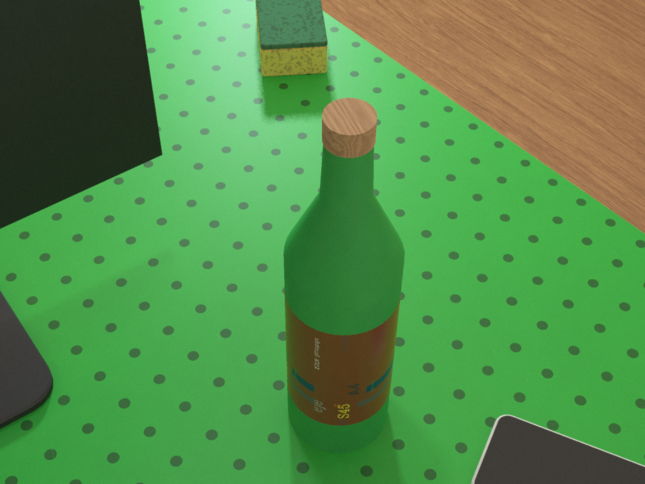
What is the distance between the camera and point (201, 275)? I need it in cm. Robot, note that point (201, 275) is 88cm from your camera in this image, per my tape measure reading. 88cm.
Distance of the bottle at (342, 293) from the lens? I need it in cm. About 62.8cm.
